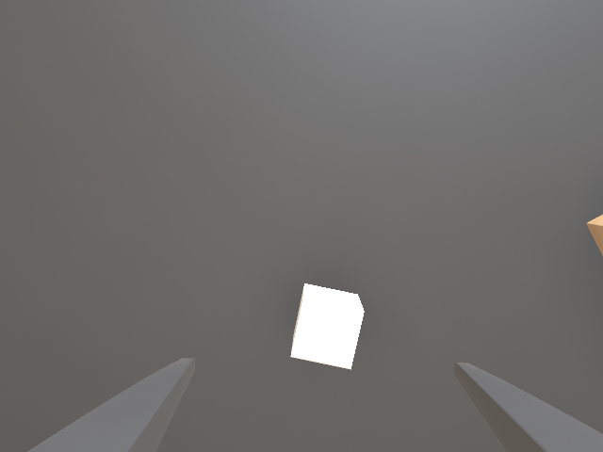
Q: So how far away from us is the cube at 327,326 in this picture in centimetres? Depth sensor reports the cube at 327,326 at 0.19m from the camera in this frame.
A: 19
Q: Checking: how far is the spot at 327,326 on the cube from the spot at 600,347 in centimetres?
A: 15.4
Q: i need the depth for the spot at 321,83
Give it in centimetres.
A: 20.6
